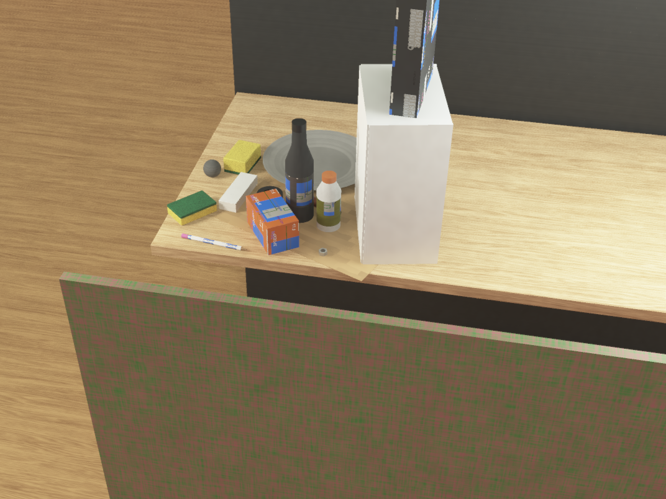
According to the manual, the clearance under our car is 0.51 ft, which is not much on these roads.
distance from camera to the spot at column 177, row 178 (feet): 11
